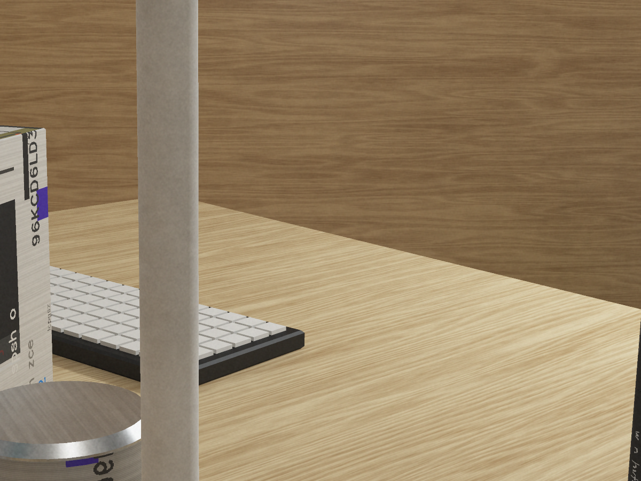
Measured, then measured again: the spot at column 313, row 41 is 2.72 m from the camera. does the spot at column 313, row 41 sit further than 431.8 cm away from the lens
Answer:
no
